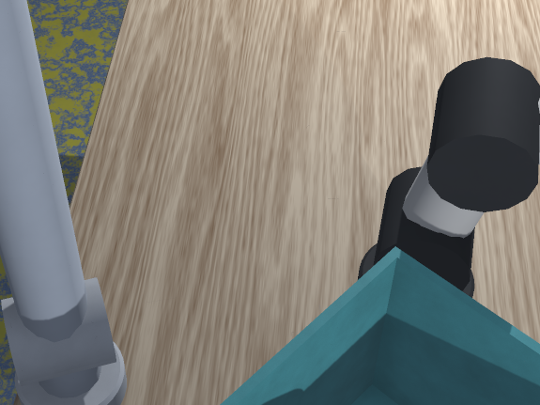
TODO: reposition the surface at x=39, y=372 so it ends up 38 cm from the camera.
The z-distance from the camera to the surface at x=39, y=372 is 90.7 cm.
